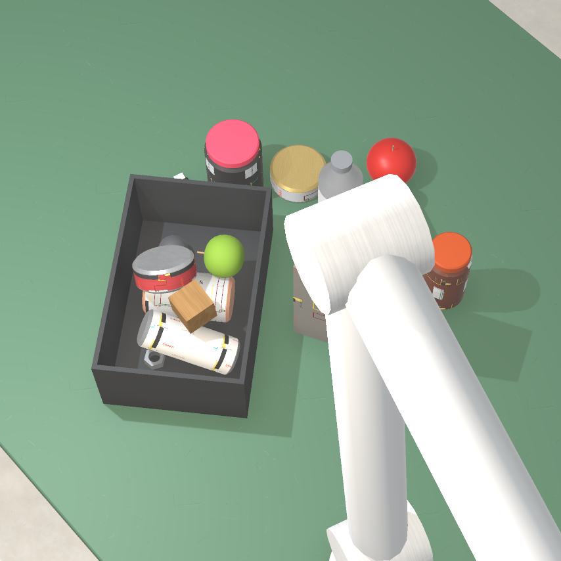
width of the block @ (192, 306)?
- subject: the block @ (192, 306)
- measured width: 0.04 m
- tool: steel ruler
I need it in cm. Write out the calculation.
Physical size ≈ 4.0 cm (as stated)
No estimate is needed, so the answer is 4.0 cm.
